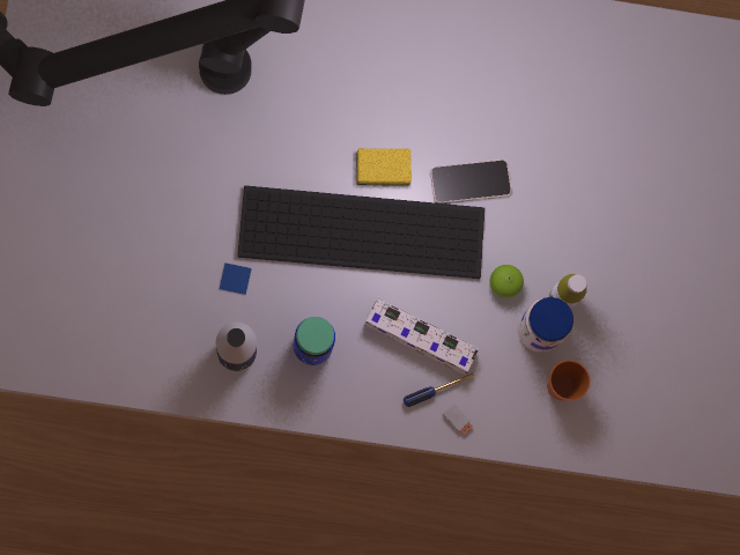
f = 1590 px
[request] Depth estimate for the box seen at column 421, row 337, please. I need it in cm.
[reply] 278 centimetres
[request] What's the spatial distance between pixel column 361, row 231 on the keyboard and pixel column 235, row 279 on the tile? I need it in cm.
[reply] 24 centimetres
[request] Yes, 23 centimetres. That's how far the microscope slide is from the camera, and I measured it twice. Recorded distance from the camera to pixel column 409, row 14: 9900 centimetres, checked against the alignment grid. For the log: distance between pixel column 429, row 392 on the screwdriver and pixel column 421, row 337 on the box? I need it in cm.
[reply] 10 centimetres
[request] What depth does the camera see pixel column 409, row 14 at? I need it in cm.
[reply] I think there's been a mix-up: it looks like 294 centimetres, not 9900 centimetres.
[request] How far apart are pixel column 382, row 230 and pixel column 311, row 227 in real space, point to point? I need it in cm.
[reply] 13 centimetres
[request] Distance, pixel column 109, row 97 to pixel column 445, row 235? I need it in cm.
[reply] 65 centimetres
